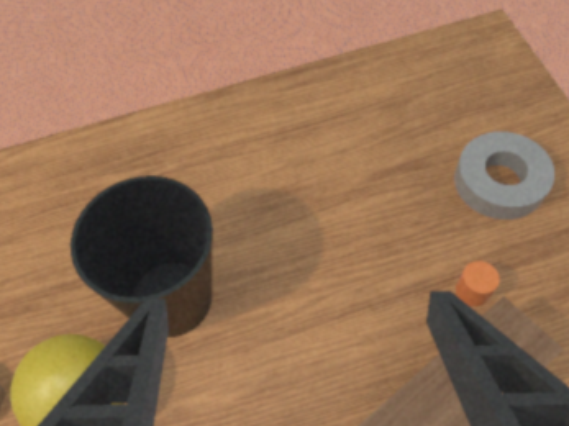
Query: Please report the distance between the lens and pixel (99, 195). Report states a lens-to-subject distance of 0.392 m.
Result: 0.392 m.
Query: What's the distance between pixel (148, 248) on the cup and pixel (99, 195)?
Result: 0.073 m.
